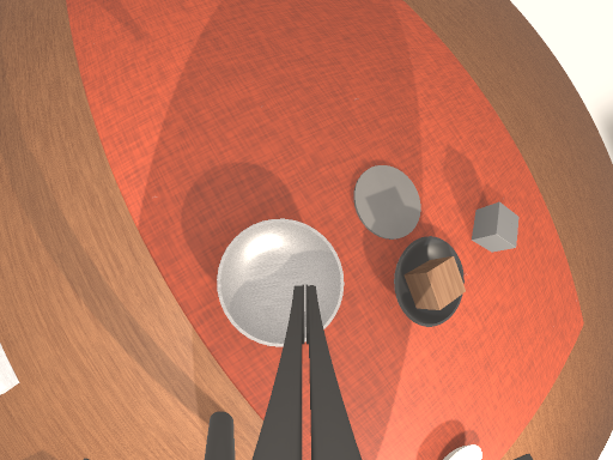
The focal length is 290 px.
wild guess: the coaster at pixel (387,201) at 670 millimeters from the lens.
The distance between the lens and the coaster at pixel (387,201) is 323 millimeters.
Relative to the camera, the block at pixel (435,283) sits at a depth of 269 millimeters.
